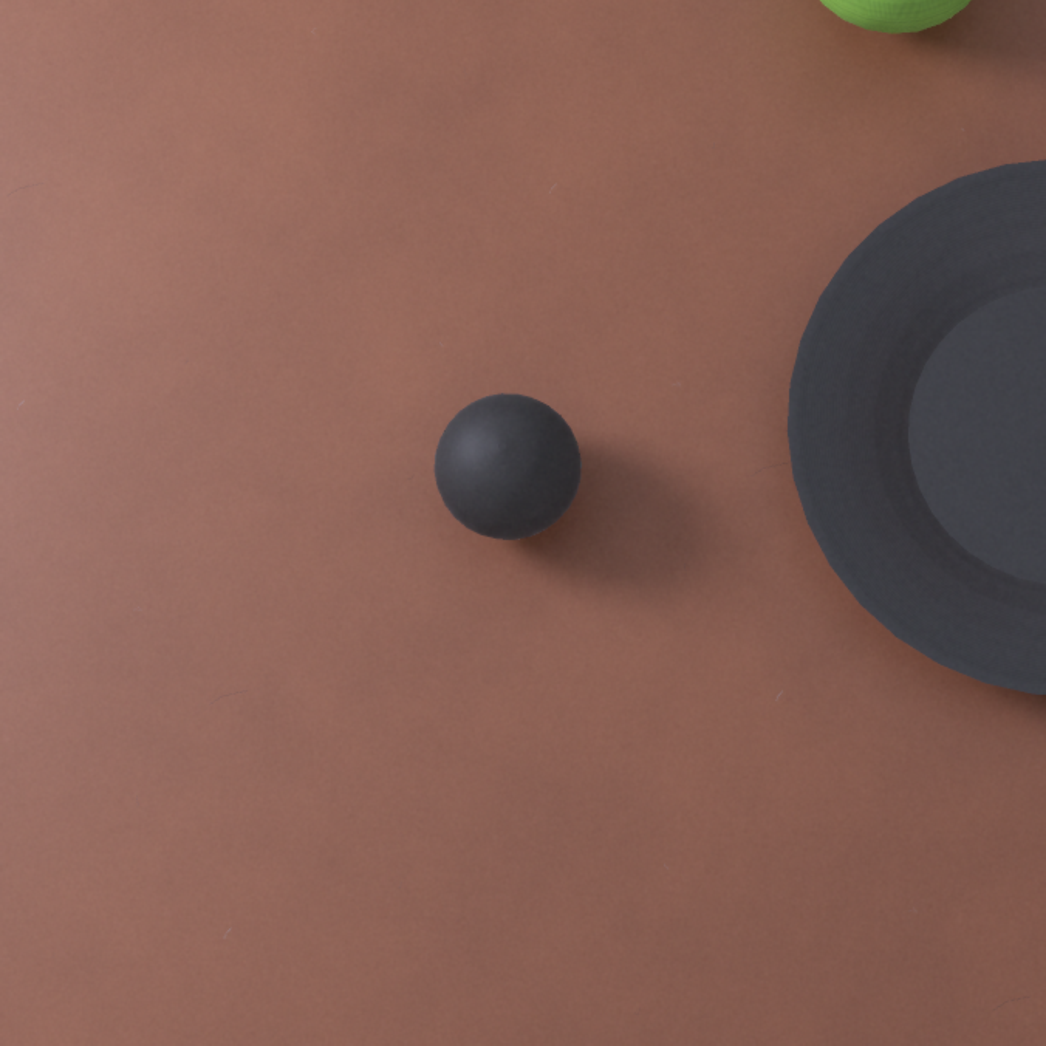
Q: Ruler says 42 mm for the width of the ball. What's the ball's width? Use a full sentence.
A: In reality, the ball is 42 mm wide.
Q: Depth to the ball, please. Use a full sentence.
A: In camera coordinates, the ball has a depth of 961 mm.
